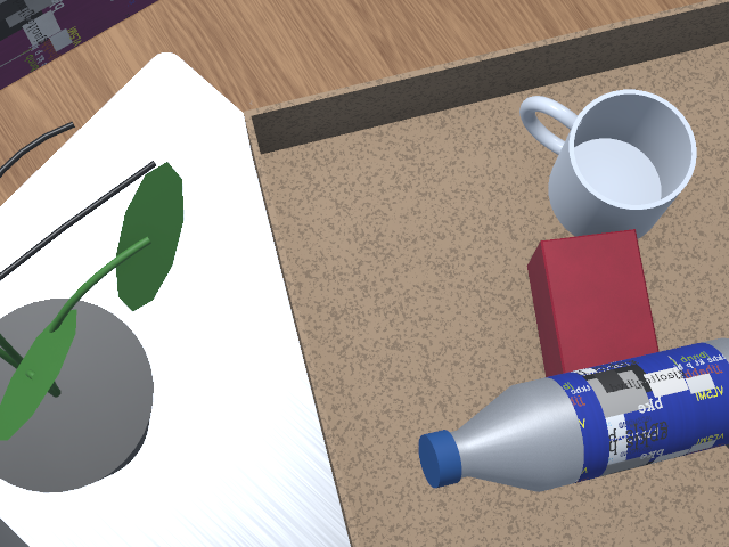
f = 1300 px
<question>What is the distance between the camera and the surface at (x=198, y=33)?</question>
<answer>90.6 cm.</answer>
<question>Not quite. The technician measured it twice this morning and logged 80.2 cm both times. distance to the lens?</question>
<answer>That's given as 80.2 cm.</answer>
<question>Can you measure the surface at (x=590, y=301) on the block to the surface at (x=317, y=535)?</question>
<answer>Straight line: 19.9 cm.</answer>
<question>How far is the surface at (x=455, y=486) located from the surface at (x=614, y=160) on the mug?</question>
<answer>21.7 cm</answer>
